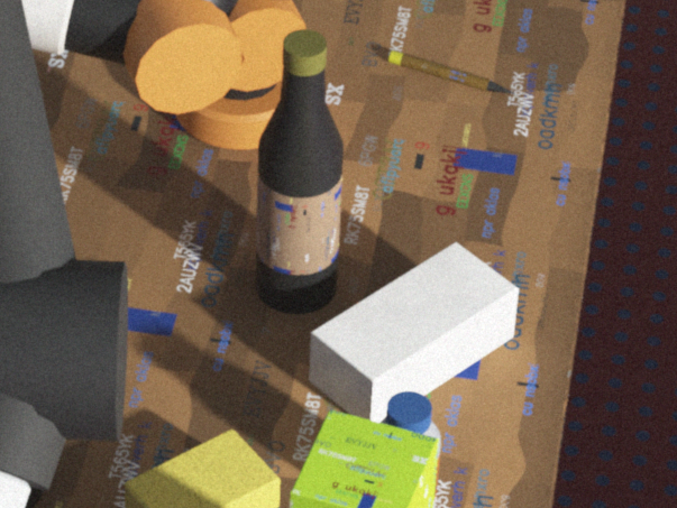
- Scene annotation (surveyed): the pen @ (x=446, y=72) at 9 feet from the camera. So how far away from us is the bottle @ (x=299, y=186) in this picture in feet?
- Approximately 8 feet.
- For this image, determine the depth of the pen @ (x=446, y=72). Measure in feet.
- 9 feet.
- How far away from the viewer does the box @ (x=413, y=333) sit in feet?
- Approximately 8 feet.
